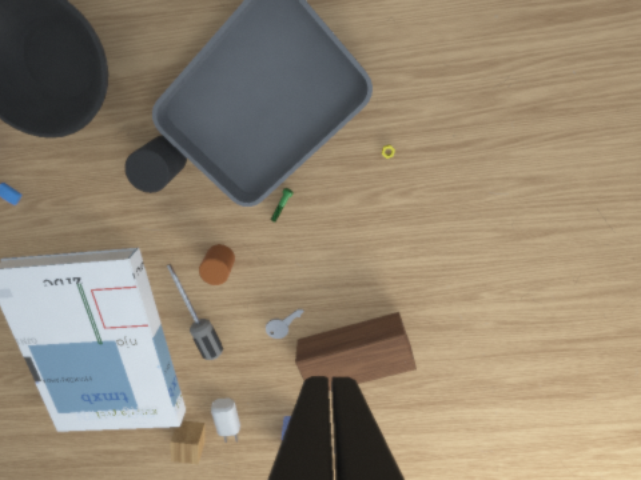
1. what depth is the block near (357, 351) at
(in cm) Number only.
43.1
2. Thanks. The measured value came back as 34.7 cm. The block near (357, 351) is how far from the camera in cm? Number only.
34.7
